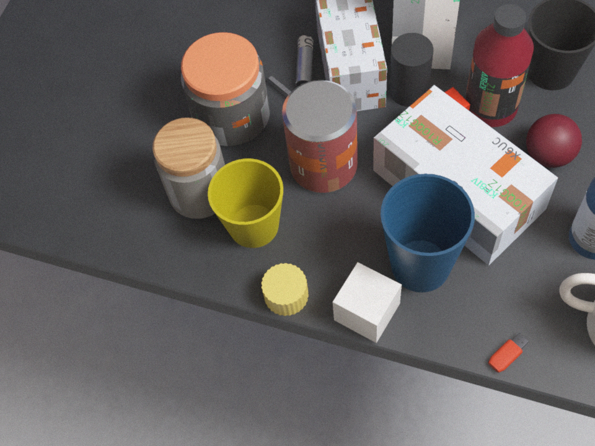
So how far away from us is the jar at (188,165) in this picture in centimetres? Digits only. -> 86.8
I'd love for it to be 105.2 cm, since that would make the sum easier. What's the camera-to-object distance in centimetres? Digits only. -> 86.8
